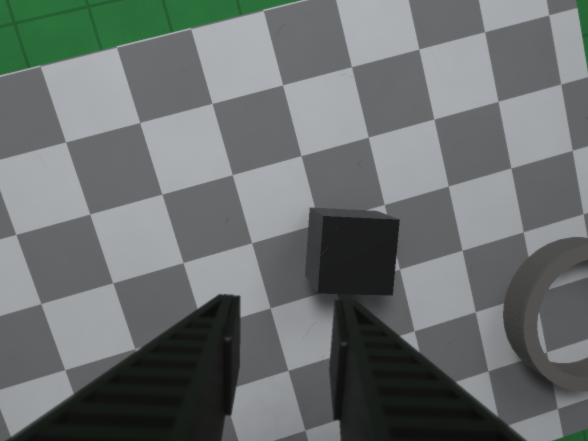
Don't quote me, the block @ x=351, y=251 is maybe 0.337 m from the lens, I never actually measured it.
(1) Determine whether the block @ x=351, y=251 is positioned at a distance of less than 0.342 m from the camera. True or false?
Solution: true
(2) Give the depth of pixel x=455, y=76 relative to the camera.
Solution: 0.328 m
